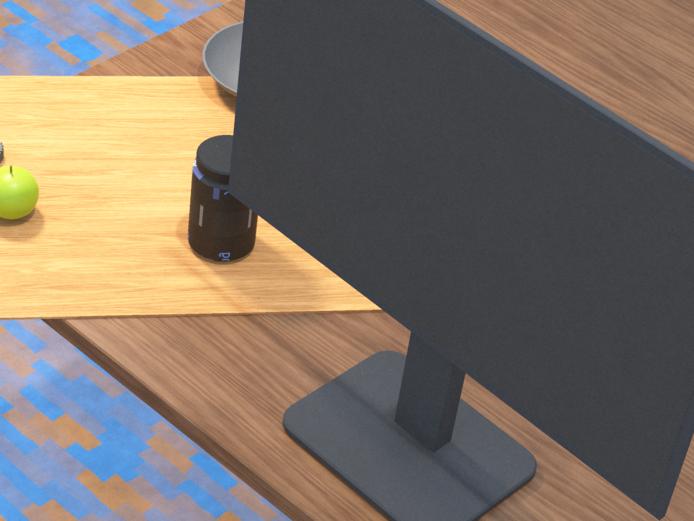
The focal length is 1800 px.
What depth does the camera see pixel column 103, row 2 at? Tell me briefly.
Maybe 3.89 m.
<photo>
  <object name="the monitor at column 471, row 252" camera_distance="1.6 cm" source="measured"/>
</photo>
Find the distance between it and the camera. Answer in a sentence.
1.6 cm can't be right. It looks like about 1.6 m.
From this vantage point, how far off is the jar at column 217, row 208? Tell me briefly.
1.92 m or so.
